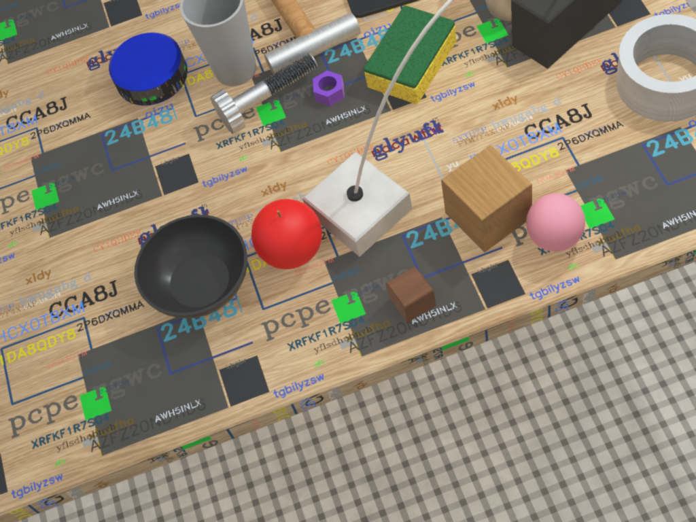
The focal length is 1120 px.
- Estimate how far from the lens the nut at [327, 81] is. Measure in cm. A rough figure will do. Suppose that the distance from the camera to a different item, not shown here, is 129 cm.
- I'd estimate 125 cm.
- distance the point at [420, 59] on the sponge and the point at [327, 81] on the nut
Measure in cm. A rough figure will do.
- The distance is about 11 cm.
